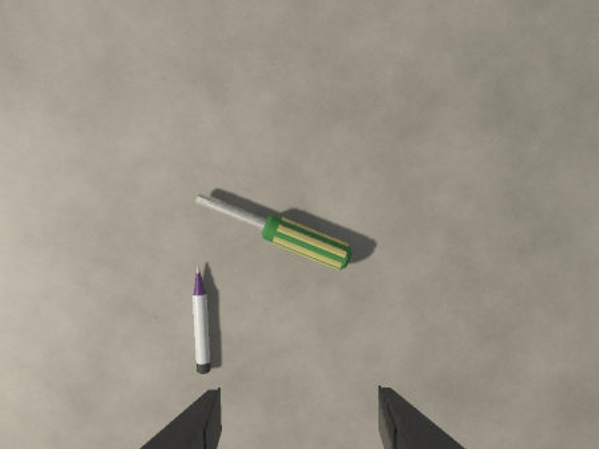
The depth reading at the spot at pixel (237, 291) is 46.3 centimeters.
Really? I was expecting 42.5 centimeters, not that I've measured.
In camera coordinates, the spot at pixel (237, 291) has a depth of 46.3 centimeters.
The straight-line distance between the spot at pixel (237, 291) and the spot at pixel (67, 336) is 14.4 centimeters.
